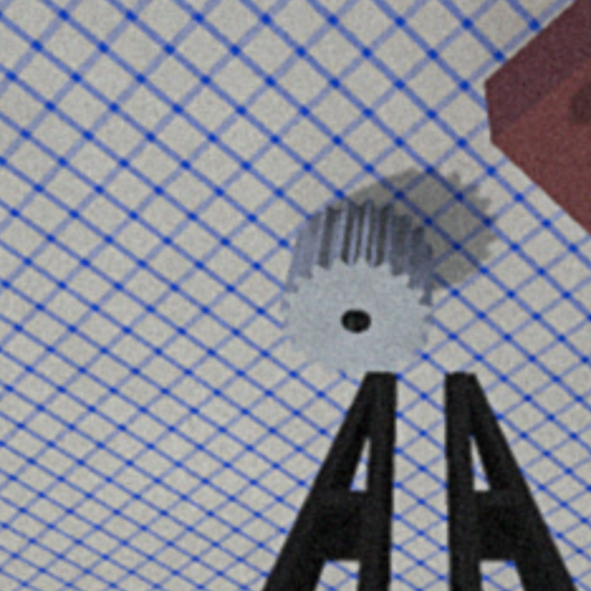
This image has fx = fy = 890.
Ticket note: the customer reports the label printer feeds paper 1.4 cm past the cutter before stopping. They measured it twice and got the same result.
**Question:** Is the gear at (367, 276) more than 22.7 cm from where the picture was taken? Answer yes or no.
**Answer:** No.

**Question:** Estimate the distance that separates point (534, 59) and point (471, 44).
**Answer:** 1.6 cm.

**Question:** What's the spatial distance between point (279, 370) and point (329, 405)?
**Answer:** 1.8 cm.

